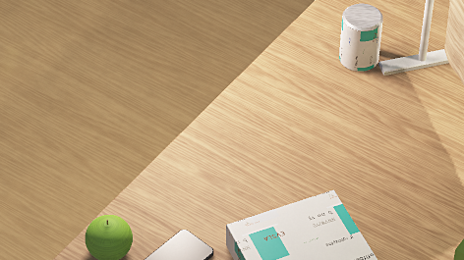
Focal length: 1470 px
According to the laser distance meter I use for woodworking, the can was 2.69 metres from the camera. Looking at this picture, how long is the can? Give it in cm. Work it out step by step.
Depth = 269.0 cm, as given
Edges: (357, 71), (364, 3)
Span in the image = √((364 - 357)² + (71 - 3)²) = 68 px
Real span = depth · span in the image / focal length = 269.0 · 68 / 1470 = 12.4 cm
